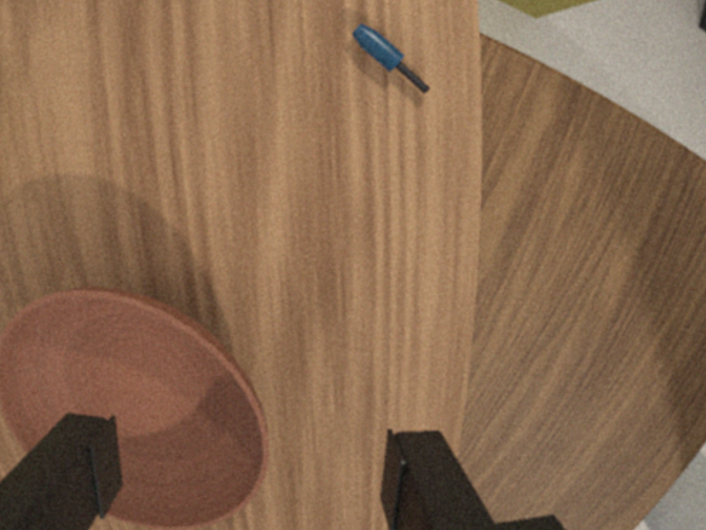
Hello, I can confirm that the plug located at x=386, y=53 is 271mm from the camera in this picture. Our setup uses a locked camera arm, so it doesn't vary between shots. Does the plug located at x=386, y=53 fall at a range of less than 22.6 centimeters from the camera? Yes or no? no
